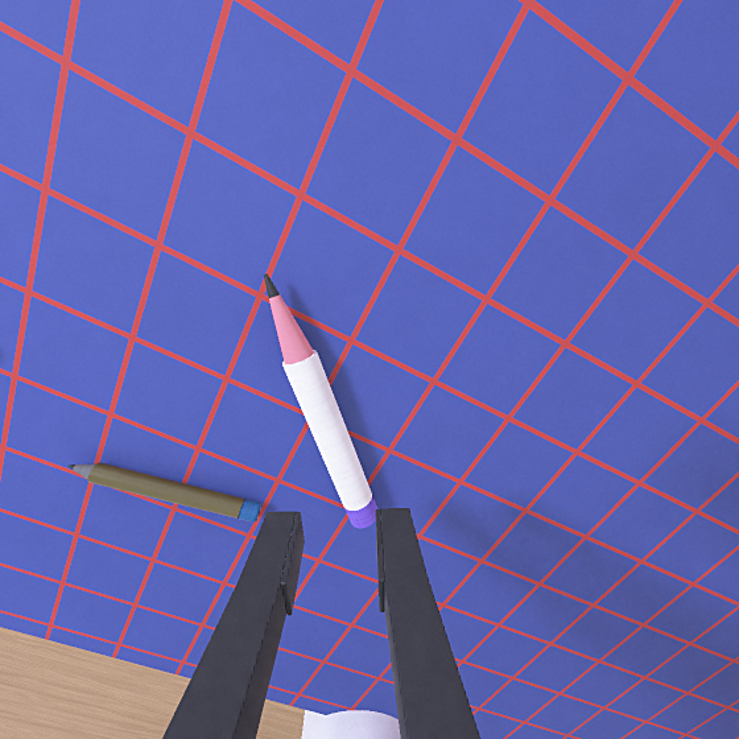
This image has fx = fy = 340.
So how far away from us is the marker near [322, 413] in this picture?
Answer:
Approximately 15.1 cm
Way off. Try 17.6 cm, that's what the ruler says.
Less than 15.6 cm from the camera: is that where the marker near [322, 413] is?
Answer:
No
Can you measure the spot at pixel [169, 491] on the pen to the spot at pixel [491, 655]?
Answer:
Approximately 28 cm
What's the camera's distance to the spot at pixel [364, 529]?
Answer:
Approximately 22.9 cm
